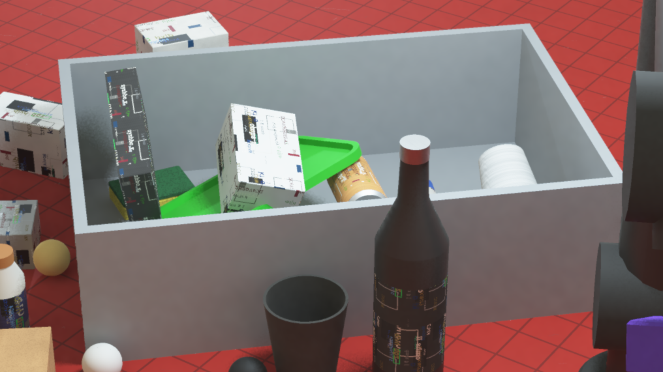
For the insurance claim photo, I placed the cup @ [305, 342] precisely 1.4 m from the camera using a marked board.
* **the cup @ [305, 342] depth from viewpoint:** 1.4 m
